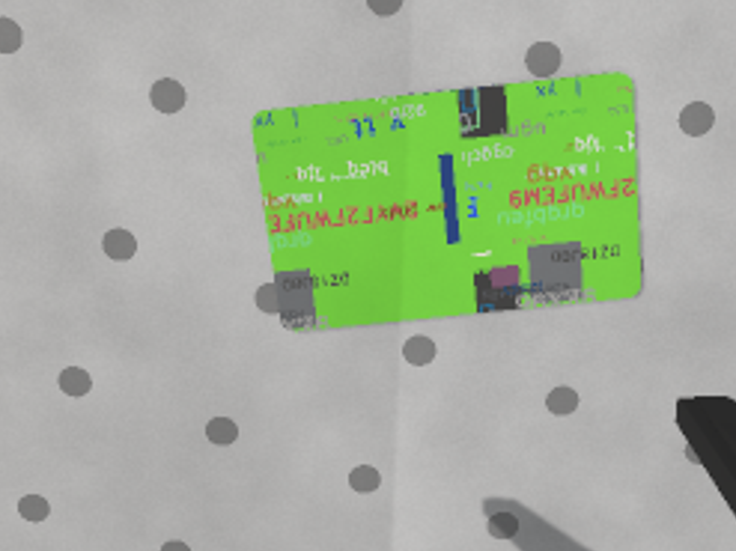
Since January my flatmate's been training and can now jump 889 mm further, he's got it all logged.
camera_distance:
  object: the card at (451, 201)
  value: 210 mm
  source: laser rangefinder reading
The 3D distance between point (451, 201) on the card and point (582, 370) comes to 49 mm.
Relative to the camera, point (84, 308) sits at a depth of 221 mm.
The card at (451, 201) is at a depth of 210 mm.
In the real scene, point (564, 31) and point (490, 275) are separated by 54 mm, point to point.
